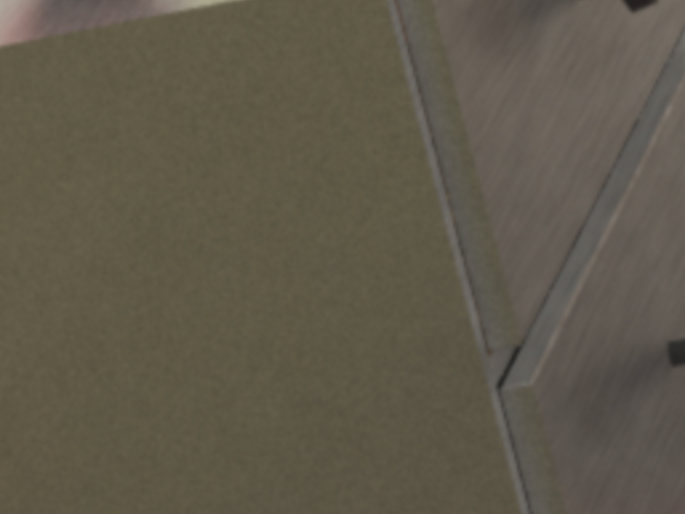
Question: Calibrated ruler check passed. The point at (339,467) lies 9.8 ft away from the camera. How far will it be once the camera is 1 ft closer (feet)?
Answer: Going by the figure you gave, it's 8.8 ft.

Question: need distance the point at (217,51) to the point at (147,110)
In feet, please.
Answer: I get 0.1 ft.

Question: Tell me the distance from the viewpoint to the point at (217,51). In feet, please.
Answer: It's 9.7 ft away.

